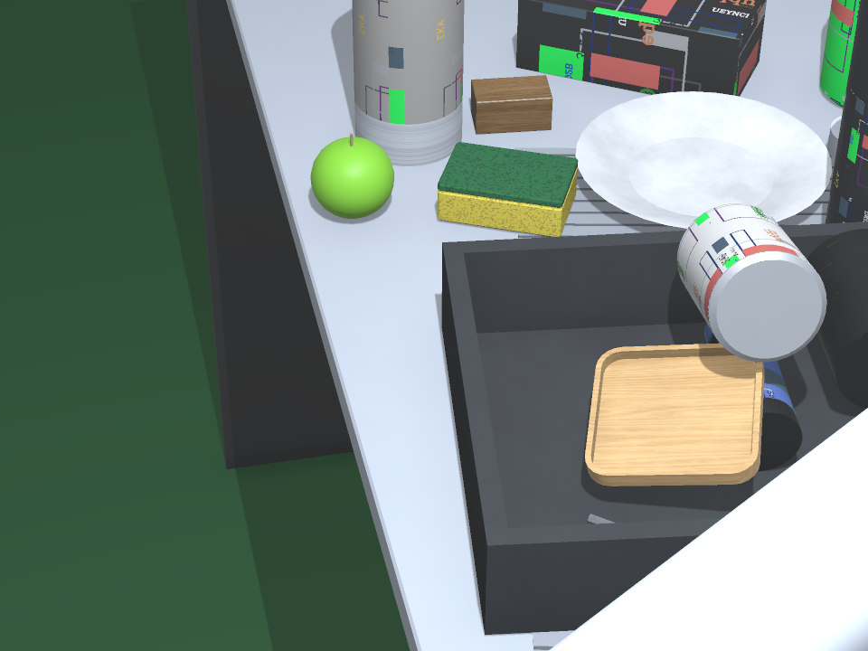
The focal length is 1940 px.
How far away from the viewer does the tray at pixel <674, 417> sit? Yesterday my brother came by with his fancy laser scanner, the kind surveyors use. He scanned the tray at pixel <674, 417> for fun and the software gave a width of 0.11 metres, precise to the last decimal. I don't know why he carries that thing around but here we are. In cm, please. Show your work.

True size ≈ 11.0 cm (given)
Edge pixels: (590, 415), (761, 415)
Apparent size = 761 − 590 = 171 px
Depth = focal length × true size ÷ apparent size = 1940 × 11.0 ÷ 171 = 124.8 cm
